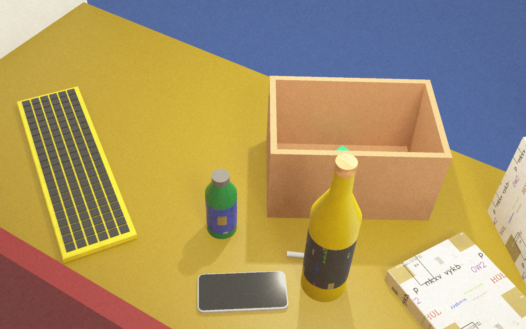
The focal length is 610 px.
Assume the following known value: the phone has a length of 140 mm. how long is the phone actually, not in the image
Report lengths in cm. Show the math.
True size = 14.0 cm (given)
There's nothing to calculate: the length is 14.0 cm.
